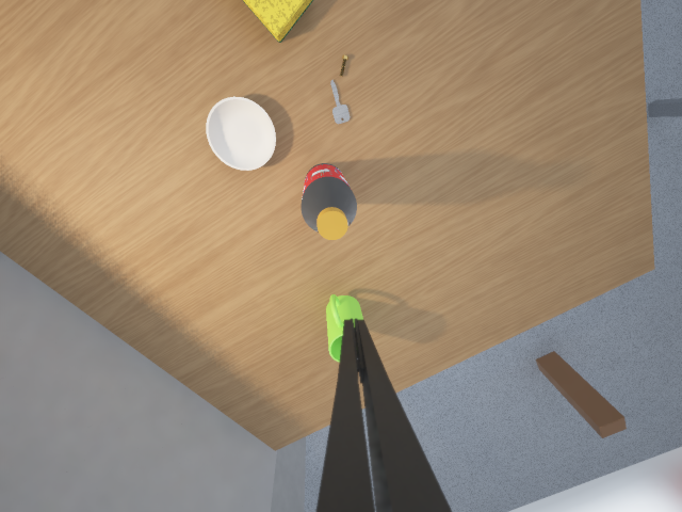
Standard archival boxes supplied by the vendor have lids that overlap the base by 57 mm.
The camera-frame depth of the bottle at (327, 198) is 285 mm.
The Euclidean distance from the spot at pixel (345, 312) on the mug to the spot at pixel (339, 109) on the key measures 331 mm.
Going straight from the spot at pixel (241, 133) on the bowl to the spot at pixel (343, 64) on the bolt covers 173 mm.
